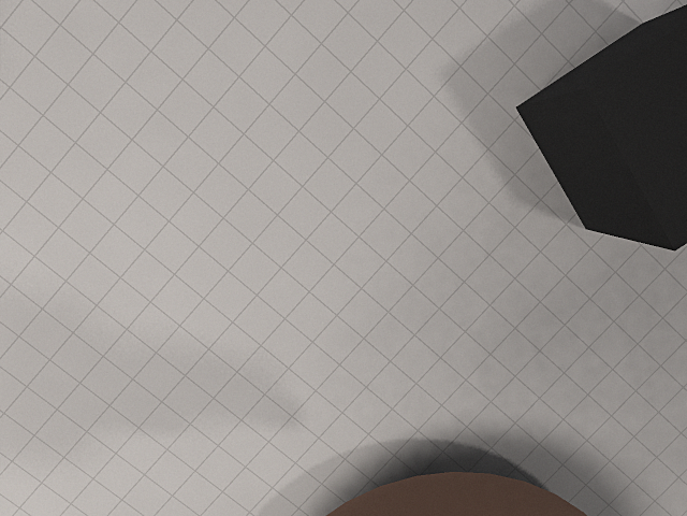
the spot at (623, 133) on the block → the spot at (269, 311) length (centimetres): 13
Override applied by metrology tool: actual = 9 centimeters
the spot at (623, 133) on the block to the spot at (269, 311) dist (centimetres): 9
